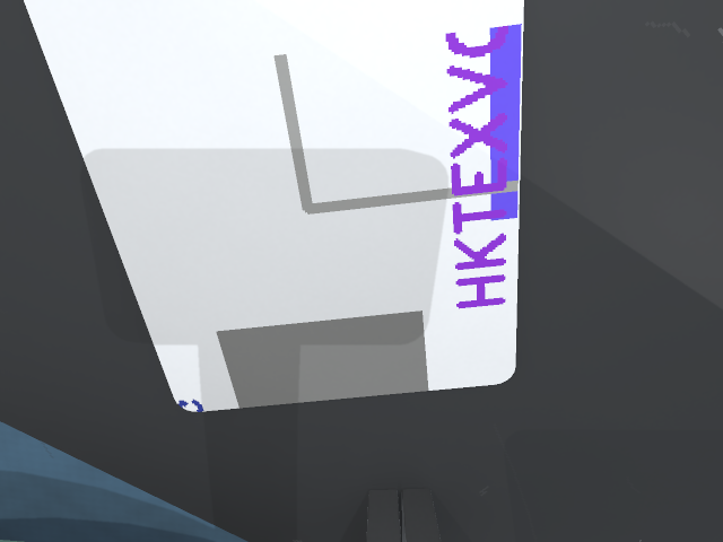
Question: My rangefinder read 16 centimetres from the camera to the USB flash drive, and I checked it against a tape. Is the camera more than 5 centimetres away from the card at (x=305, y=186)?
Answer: yes

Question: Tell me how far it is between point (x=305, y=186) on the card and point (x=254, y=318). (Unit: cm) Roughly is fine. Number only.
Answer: 2

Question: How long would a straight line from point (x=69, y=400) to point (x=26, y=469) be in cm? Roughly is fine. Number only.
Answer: 2

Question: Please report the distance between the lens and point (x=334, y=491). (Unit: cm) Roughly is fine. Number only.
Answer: 10

